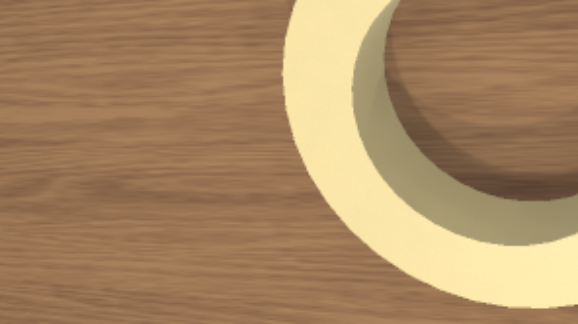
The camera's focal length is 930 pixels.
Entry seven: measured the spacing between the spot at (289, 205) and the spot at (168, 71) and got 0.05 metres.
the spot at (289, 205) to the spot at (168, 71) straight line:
0.05 metres
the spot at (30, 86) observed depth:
0.29 metres
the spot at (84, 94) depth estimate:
0.28 metres
